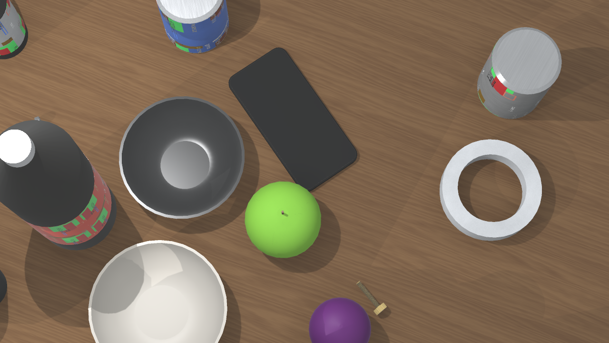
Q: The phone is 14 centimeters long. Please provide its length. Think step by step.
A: Actual size = 14.0 cm (given)
No estimate is needed, so the answer is 14.0 cm.
